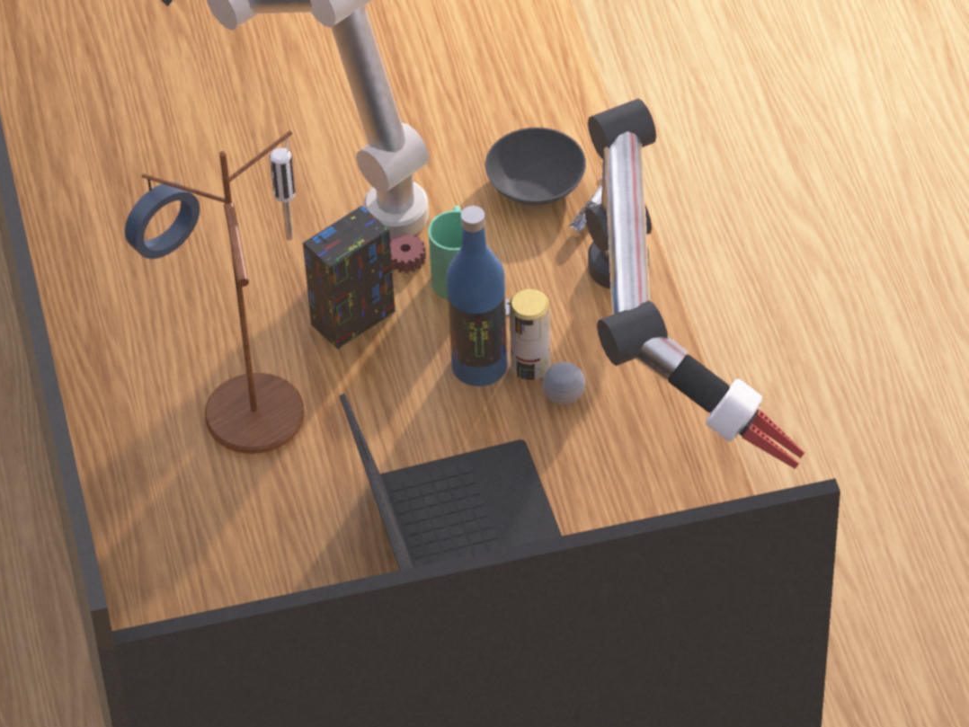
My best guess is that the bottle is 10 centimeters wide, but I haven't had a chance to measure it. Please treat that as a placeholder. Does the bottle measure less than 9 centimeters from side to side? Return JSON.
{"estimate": true}

